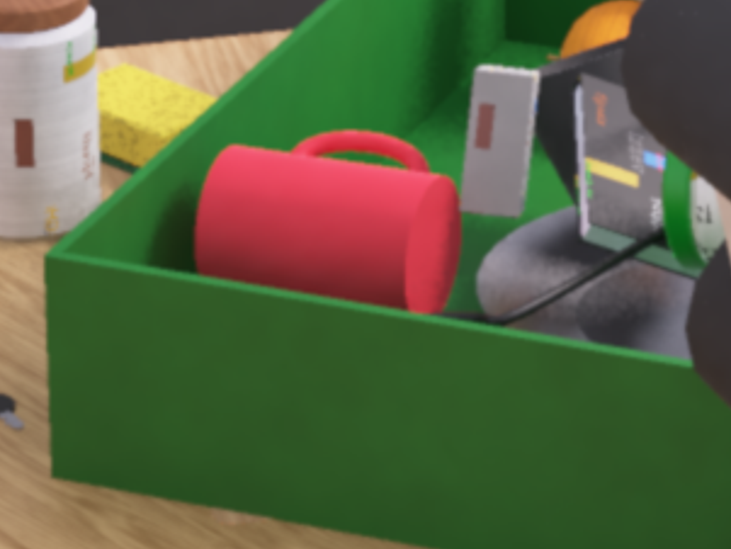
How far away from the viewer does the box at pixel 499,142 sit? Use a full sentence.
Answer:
The range from the camera to the box at pixel 499,142 is 2.75 m.
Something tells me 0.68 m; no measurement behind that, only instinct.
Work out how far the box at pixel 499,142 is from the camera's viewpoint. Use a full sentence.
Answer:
The box at pixel 499,142 sits 2.75 m from the camera.
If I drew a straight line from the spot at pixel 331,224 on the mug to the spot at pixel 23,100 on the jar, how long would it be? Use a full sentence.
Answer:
As the crow flies, the spot at pixel 331,224 on the mug to the spot at pixel 23,100 on the jar is 0.25 m.
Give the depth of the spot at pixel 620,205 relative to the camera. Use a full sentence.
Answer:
Measured from the camera, the spot at pixel 620,205 is 2.73 m away.
